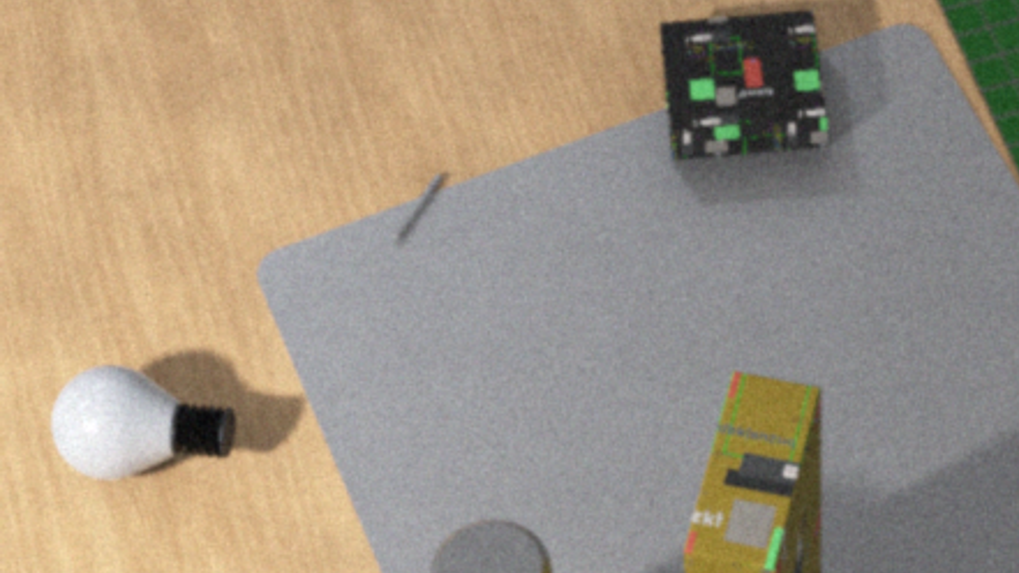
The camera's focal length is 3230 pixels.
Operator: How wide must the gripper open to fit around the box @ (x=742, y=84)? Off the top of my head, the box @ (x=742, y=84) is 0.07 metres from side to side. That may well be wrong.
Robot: Somewhere near 0.08 metres.
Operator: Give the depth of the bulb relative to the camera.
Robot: It's about 1.54 metres away.
